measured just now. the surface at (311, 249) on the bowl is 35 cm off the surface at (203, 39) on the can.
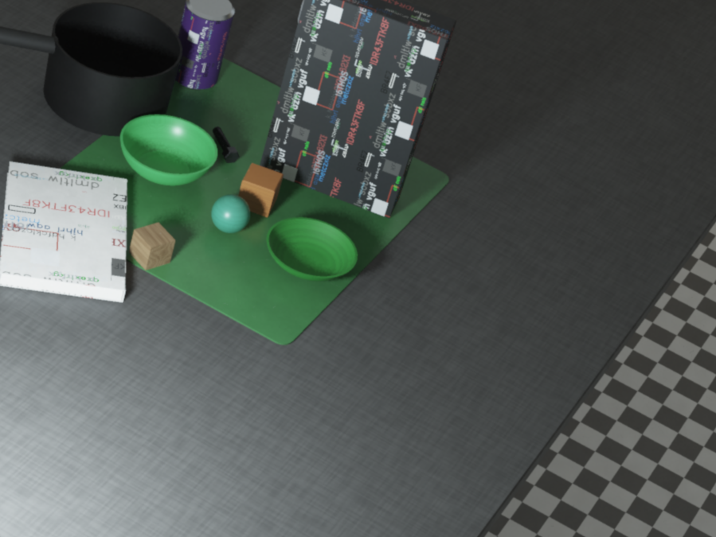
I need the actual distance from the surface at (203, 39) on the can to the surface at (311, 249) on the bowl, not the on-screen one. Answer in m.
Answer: 0.35m
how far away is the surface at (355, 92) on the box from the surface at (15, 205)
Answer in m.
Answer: 0.45m
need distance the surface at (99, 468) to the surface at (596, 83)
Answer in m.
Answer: 1.16m
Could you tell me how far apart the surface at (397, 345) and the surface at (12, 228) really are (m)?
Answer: 0.48m
